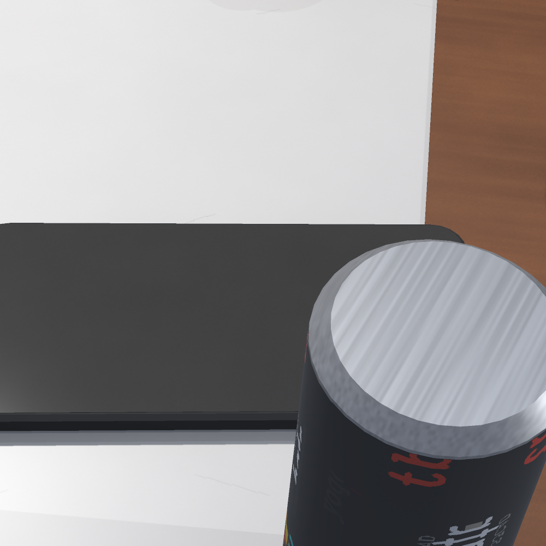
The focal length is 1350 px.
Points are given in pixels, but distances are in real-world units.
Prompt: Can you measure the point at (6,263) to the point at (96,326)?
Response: 1.5 inches

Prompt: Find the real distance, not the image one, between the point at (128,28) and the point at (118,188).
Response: 3.3 inches

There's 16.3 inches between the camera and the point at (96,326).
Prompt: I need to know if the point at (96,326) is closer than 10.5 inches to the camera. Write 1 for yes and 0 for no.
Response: 0

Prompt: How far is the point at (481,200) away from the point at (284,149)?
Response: 2.8 inches

